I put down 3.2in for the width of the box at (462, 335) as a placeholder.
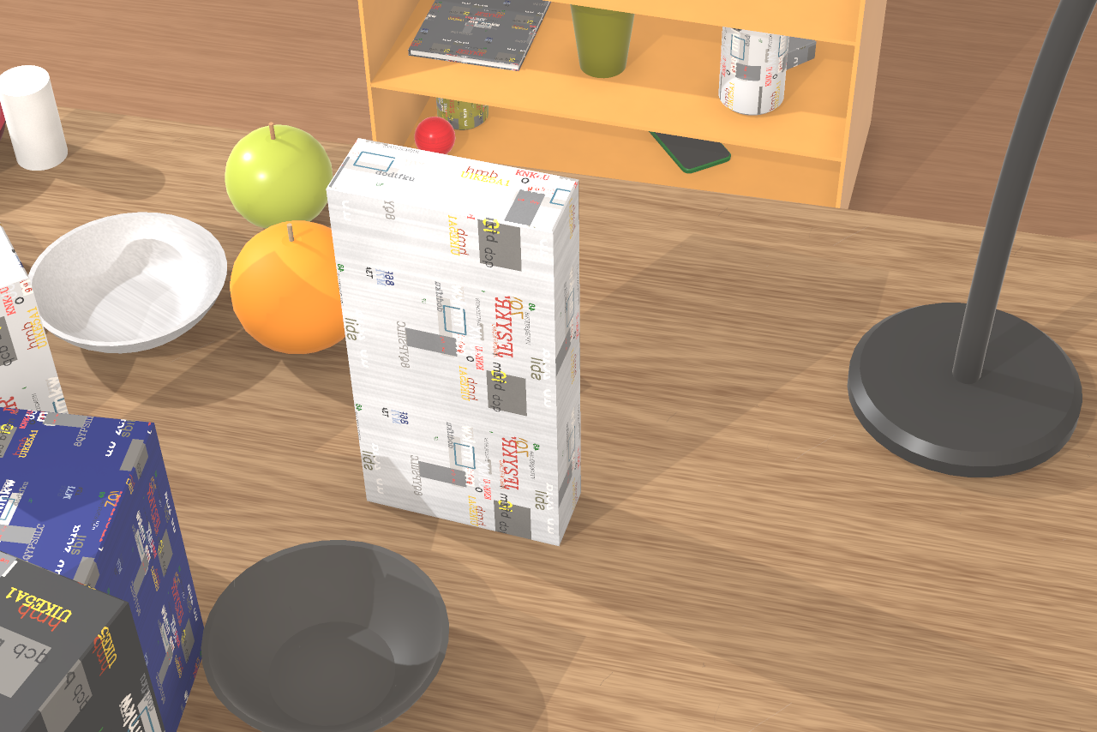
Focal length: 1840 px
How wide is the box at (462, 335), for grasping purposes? Close to 4.1in.
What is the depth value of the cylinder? About 41.6in from the camera.
